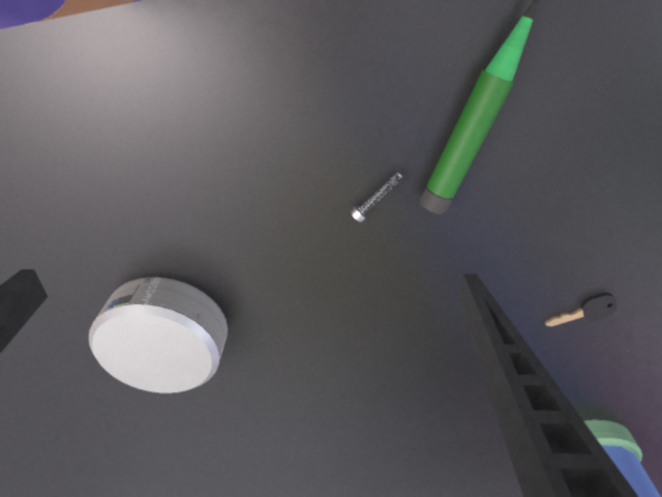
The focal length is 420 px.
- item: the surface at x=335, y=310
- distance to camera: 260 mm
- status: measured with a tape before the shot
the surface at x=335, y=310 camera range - 260 mm
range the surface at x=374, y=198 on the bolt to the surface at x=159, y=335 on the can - 140 mm
